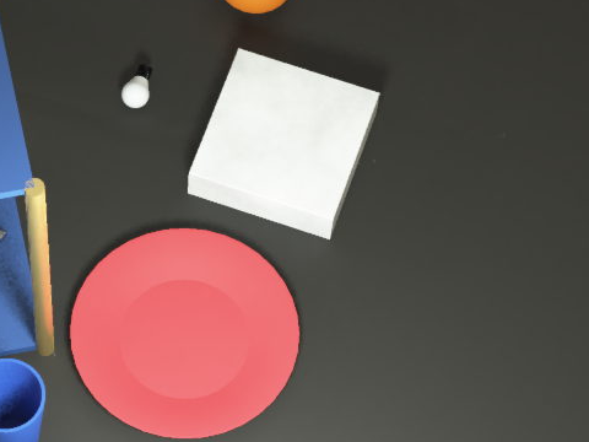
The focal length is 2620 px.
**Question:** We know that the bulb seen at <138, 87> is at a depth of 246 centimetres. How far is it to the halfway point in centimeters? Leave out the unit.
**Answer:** 123

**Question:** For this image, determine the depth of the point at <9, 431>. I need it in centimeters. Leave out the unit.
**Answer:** 221

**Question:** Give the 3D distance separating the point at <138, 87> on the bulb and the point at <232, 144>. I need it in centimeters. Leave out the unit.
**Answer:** 11

